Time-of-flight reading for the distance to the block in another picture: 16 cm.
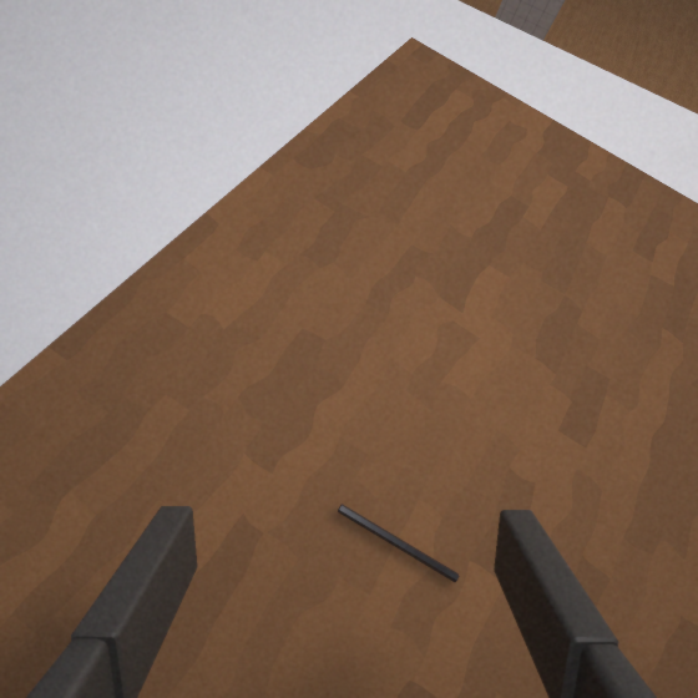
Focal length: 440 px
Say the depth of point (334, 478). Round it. 16 cm
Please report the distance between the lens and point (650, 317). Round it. 21 cm
